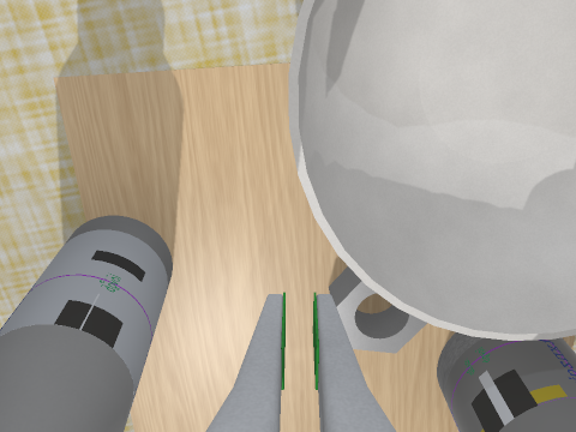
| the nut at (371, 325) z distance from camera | 25.6 cm |
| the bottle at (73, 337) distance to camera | 16.2 cm |
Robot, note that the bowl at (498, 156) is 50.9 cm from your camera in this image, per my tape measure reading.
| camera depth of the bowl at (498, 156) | 50.9 cm |
